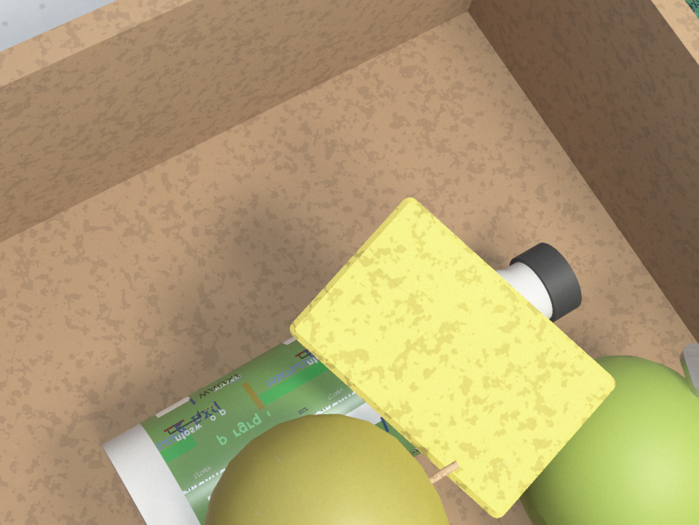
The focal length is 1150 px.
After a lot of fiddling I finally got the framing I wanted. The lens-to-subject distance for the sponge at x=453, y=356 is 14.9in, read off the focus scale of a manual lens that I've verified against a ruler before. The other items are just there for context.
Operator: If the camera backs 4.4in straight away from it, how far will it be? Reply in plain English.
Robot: Going by the figure you gave, it's 19.3in.
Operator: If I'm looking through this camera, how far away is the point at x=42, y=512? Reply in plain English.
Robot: Depth: 17.3in.
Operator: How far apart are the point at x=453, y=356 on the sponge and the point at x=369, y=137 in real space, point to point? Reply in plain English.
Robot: Straight line: 6.1in.
